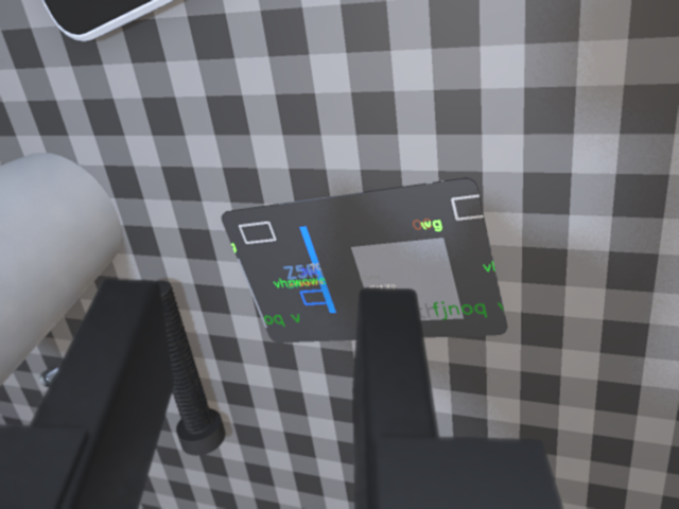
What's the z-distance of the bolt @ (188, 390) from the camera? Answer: Its depth is about 0.25 metres.
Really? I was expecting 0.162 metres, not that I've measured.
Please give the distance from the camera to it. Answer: It's roughly 0.25 metres from the lens.
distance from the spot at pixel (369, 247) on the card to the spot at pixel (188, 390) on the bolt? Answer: roughly 0.098 metres
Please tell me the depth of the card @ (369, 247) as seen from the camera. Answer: That's 0.204 metres.
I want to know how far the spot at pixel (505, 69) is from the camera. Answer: Maybe 0.164 metres.
